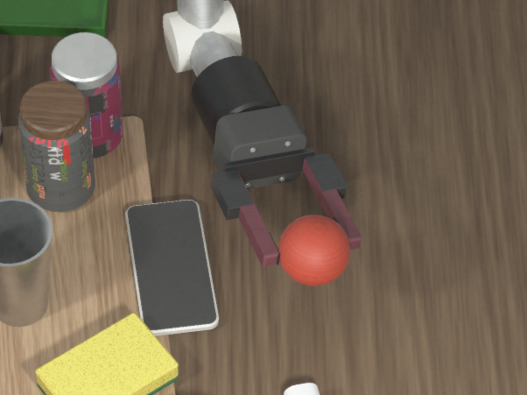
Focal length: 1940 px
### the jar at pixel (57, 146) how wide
0.06 m

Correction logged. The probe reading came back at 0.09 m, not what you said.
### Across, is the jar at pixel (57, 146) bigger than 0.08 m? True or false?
True

